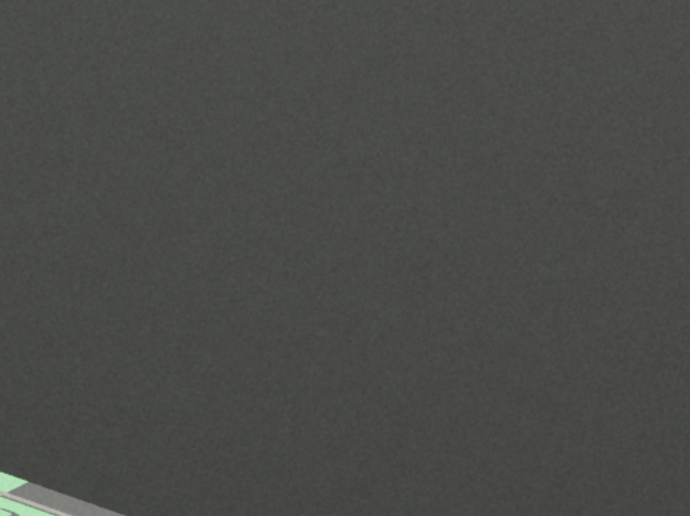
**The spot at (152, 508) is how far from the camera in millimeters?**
775 millimeters

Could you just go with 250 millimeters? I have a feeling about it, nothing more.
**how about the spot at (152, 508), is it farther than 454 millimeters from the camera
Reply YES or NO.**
YES

